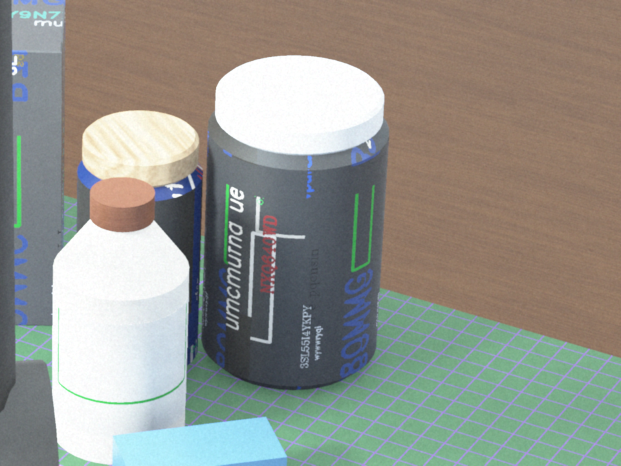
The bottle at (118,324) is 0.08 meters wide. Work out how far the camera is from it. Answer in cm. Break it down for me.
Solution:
Real span: about 8.0 cm (from the question)
Edges: (53, 320), (187, 321)
Apparent span = sqrt((187 - 53)^2 + (321 - 320)^2) = 134 px
Focal length: about 3250 px
Distance from the camera = focal length * real span / apparent span = 3250 * 8.0 / 134 = 194.0 cm
